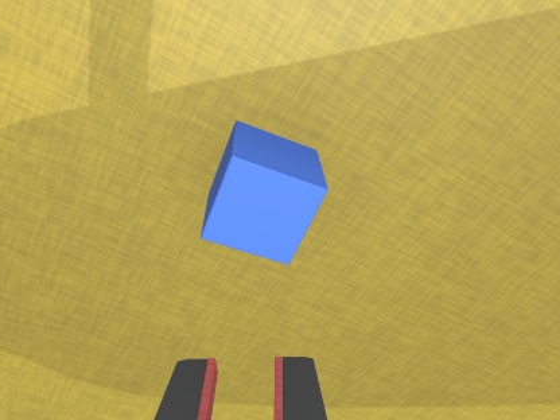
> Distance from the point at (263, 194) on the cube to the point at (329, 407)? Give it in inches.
7.3
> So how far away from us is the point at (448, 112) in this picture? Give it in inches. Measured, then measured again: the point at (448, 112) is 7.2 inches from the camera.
7.2
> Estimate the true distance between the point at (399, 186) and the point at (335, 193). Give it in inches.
1.1
